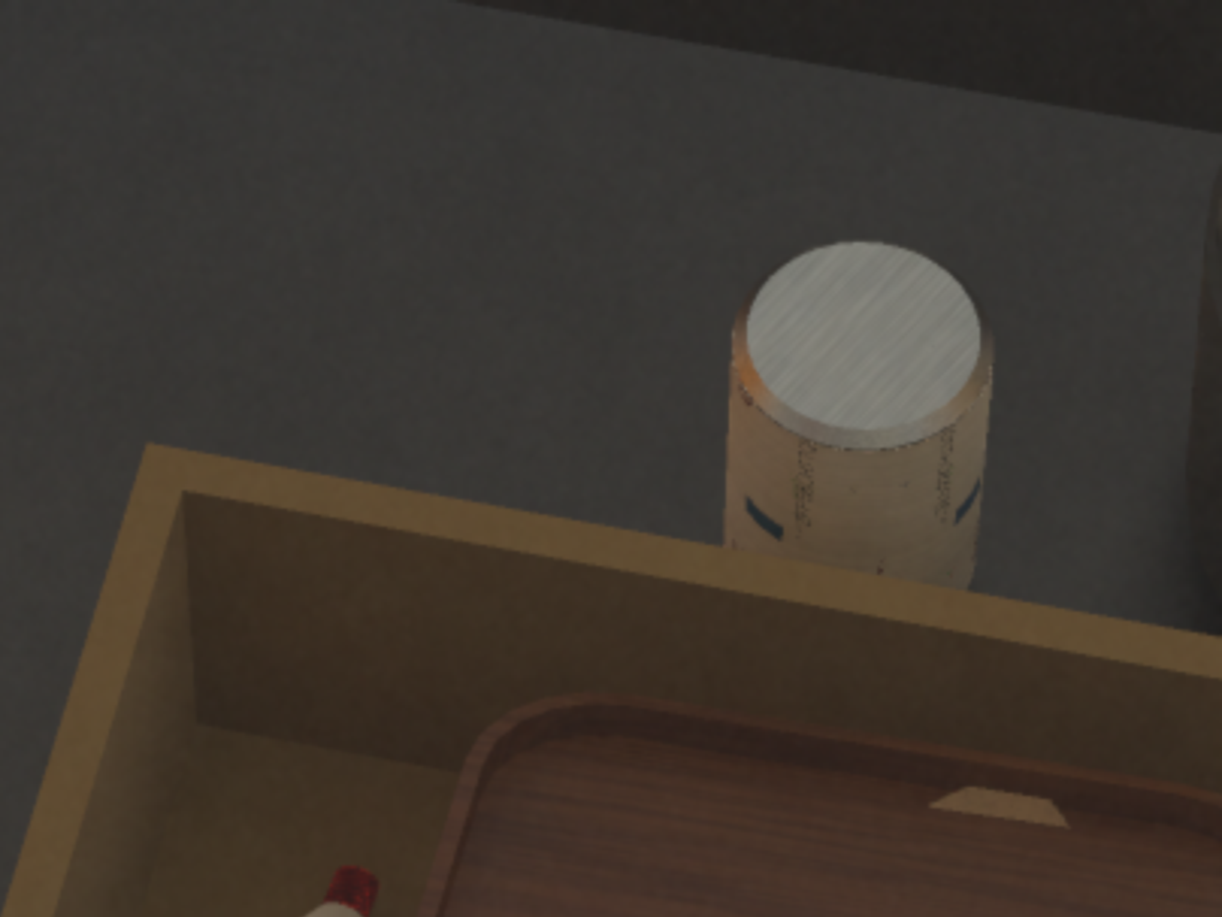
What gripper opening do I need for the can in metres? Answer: 0.07
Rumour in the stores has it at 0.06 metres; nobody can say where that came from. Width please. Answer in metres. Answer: 0.07
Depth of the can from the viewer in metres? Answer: 2.13
